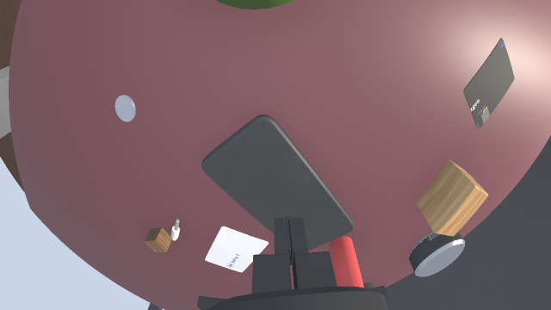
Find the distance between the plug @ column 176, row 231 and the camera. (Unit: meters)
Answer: About 0.2 m
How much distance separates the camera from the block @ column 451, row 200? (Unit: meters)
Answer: About 0.13 m
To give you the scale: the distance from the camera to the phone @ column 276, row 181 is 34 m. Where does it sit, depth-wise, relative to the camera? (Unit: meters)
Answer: 34 m can't be right. It looks like about 0.16 m.
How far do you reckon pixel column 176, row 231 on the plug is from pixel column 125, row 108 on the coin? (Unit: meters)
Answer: About 0.14 m
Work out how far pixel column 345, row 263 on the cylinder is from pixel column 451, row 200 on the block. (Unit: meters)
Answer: About 0.12 m
